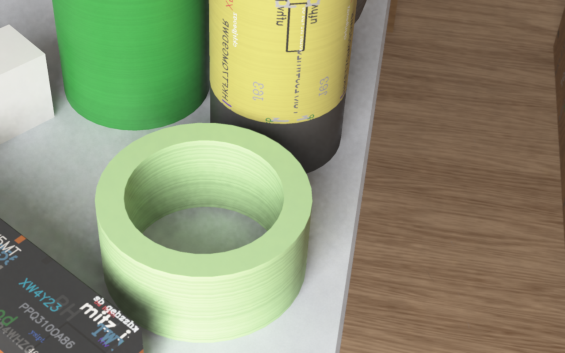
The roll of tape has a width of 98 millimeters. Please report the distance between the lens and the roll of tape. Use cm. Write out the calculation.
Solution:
True span = 9.8 cm (from the question)
Endpoints: (100, 244), (310, 220)
Span in pixels = sqrt((310 - 100)**2 + (244 - 220)**2) = 211 px
Focal length ~ 1010 px
Depth = focal length * true span / span in pixels = 1010 * 9.8 / 211 = 46.9 cm
